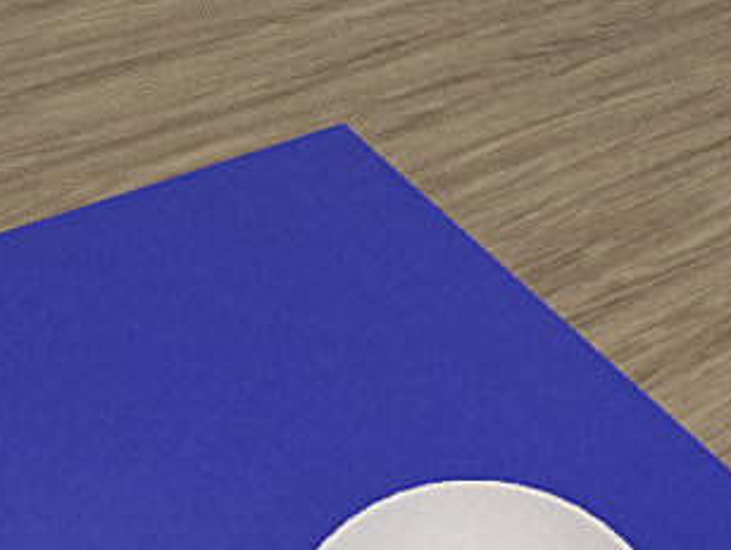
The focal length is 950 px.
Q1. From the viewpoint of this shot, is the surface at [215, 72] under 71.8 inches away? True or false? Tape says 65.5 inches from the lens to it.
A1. true

